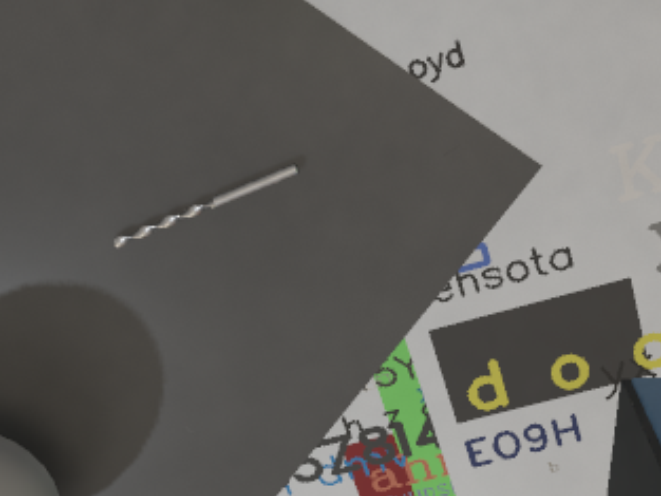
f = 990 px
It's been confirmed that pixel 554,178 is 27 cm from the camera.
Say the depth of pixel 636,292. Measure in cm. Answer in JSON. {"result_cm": 28.3}
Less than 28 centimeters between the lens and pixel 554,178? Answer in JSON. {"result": true}
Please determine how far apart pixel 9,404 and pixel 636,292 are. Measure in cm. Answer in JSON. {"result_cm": 19}
